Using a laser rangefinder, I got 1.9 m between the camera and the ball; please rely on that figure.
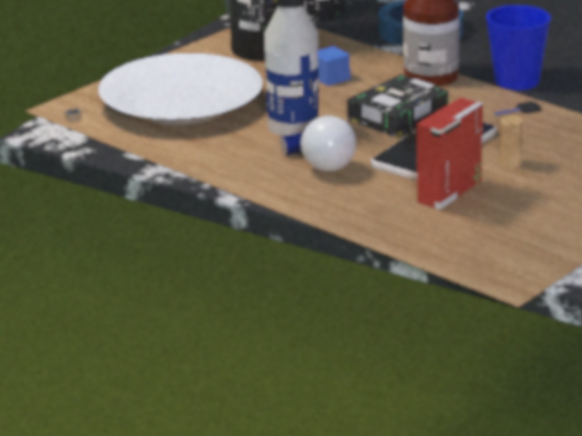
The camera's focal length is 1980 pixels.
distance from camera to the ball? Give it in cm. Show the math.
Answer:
Distance from the camera = 190.0 cm (given)
No estimate is needed, so the answer is 190.0 cm.
